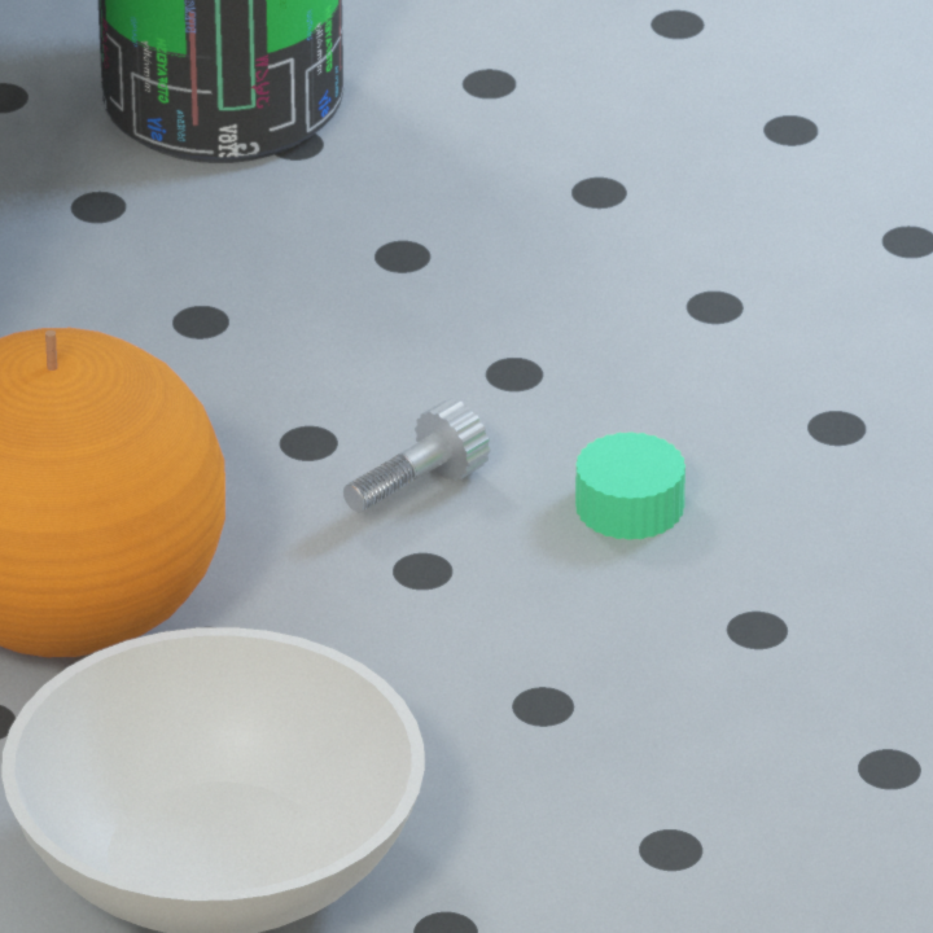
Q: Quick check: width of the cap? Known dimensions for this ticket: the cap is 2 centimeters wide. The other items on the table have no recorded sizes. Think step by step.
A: Actual span ≈ 2.0 cm (given)
So the width is 2.0 cm.
